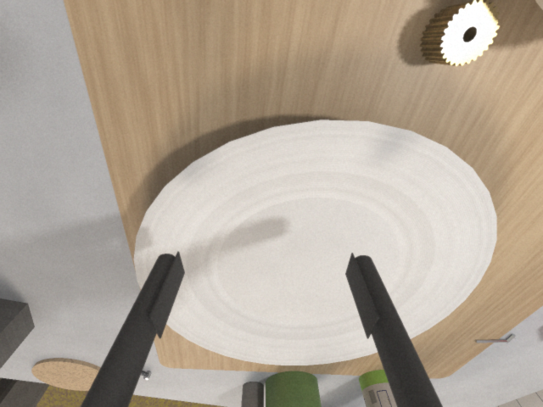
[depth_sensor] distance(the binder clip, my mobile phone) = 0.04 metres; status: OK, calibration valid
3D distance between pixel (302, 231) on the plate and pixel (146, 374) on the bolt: 0.3 metres
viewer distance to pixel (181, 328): 0.21 metres
